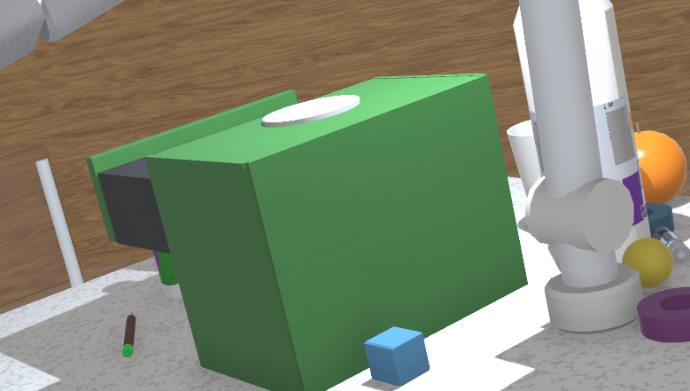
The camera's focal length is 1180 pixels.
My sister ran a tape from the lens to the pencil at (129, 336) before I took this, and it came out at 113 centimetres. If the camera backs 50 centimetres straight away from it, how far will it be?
163 centimetres
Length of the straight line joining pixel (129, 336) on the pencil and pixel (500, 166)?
roughly 39 centimetres
